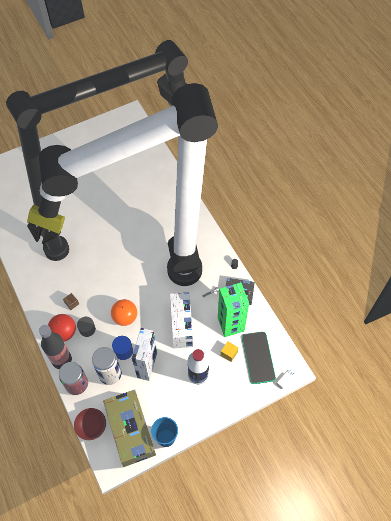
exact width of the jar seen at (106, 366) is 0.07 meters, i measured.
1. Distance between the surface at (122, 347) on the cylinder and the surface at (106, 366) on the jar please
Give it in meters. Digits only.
0.14
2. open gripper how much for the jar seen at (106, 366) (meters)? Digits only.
0.07
